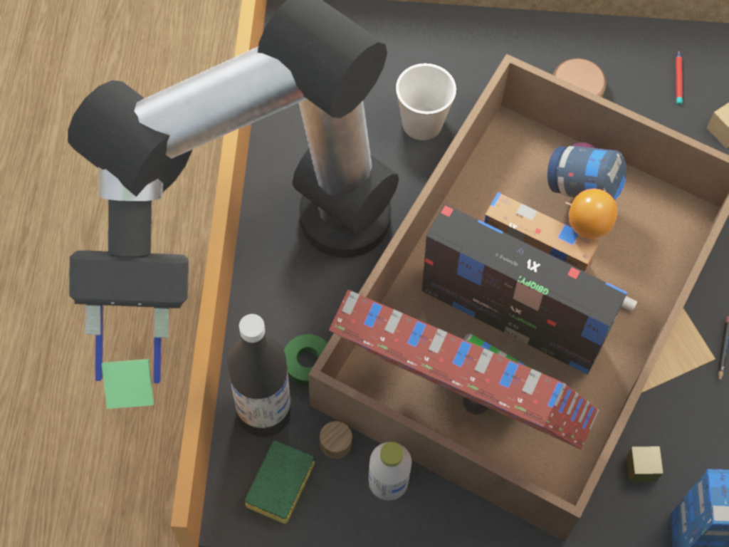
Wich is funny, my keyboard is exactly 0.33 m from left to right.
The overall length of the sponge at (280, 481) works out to 0.1 m.
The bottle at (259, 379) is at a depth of 1.64 m.
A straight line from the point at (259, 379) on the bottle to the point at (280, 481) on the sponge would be 0.19 m long.
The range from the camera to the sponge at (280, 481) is 1.76 m.
